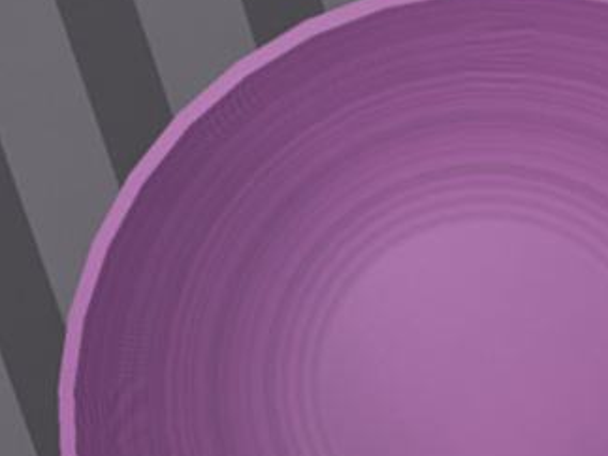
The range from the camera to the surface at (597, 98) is 22.8cm.
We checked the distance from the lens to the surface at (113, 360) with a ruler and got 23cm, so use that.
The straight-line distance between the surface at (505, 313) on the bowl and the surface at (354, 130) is 5.4cm.
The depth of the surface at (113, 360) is 23cm.
